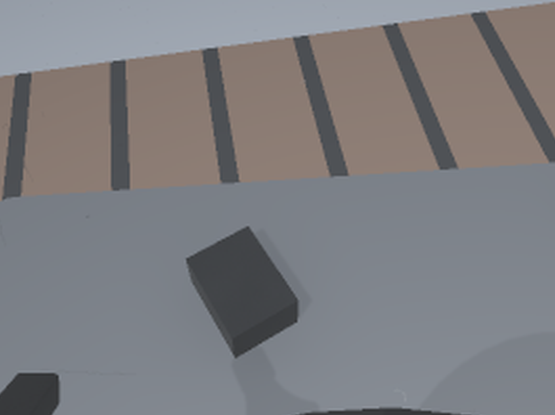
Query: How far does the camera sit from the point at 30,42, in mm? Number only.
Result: 1295
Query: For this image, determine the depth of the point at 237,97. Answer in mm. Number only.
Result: 379
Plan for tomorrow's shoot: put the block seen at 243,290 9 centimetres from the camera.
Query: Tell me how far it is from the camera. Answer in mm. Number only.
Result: 288
